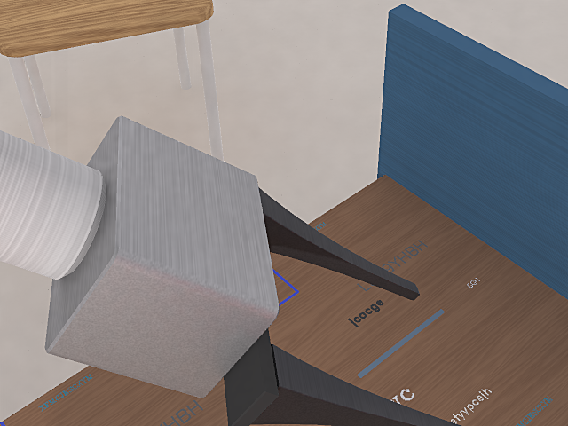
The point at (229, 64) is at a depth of 232.7 cm.
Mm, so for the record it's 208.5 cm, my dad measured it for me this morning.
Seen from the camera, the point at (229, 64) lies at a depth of 208.5 cm.
